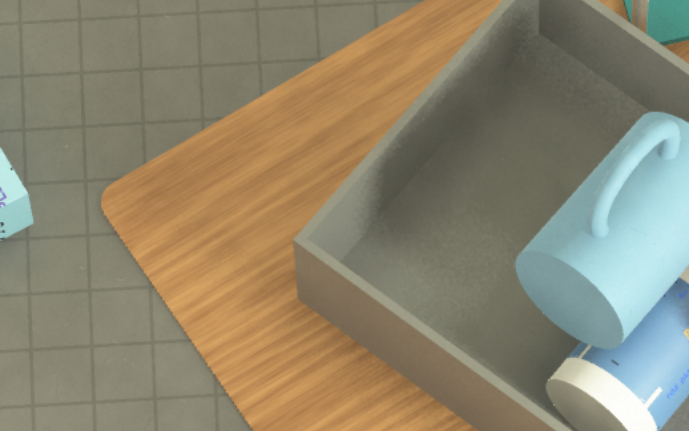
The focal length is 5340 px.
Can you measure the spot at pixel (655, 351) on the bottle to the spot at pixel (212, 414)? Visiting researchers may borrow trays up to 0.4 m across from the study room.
0.2 m

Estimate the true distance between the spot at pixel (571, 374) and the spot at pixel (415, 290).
0.1 m

